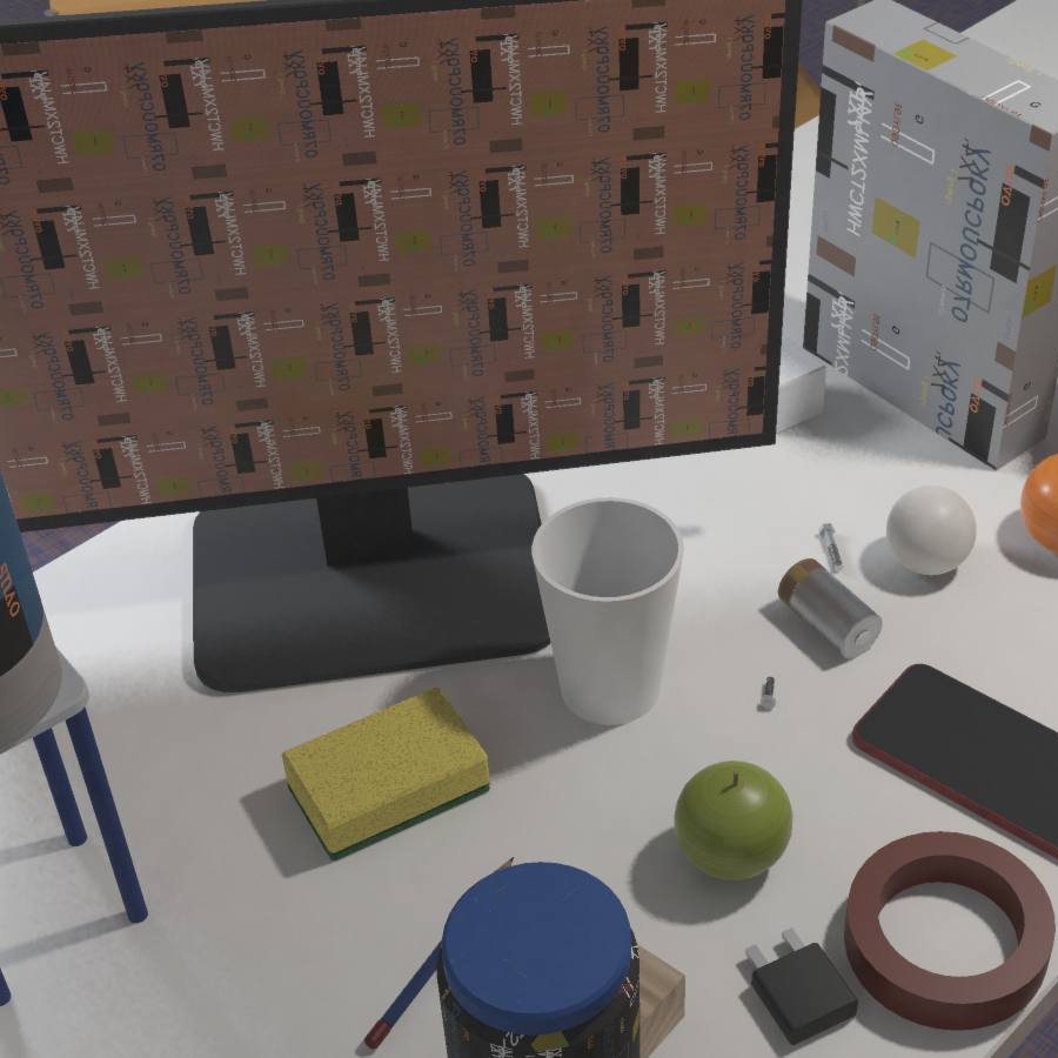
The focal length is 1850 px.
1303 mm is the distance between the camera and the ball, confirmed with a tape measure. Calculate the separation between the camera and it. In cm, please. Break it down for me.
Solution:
Distance from the camera = 130.3 cm (your figure)
So the depth is 130.3 cm.
